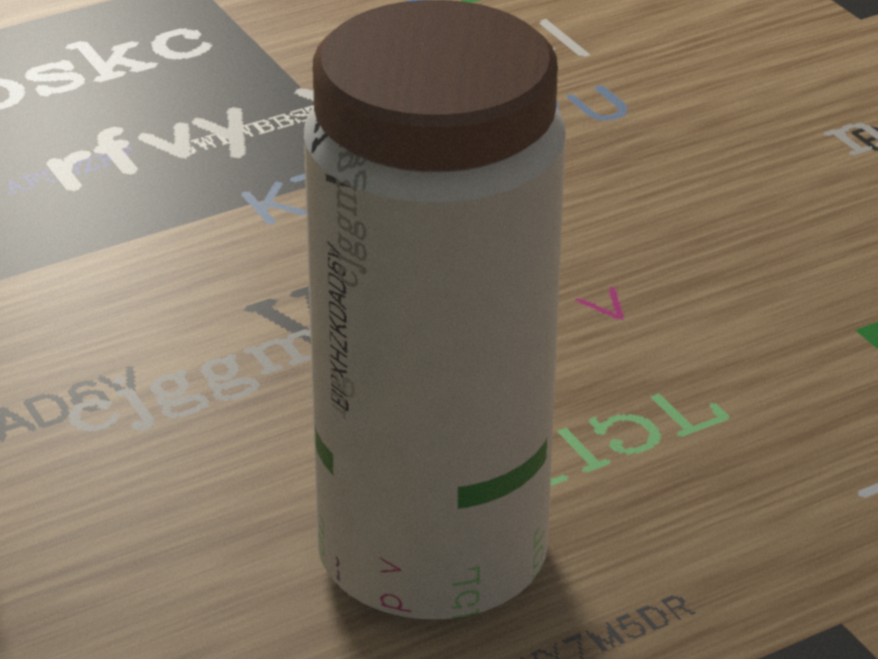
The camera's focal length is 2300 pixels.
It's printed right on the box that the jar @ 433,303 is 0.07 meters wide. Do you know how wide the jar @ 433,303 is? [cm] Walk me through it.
Real span = 7.0 cm (given)
There's nothing to calculate: the width is 7.0 cm.
